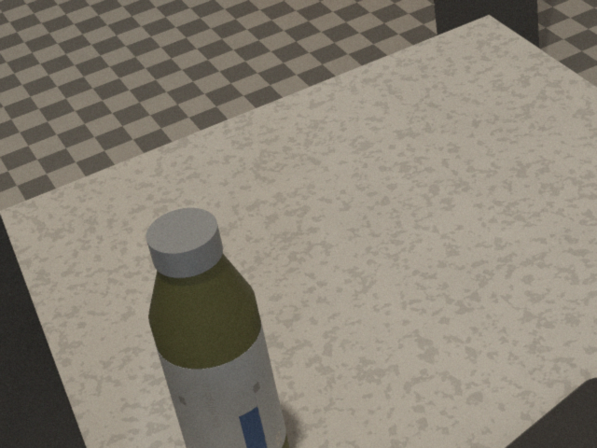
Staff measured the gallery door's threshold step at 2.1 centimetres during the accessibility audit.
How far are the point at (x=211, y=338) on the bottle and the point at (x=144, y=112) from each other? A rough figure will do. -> around 179 centimetres
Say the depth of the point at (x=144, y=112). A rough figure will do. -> around 230 centimetres
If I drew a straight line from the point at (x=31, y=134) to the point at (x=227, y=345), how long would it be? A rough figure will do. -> around 182 centimetres
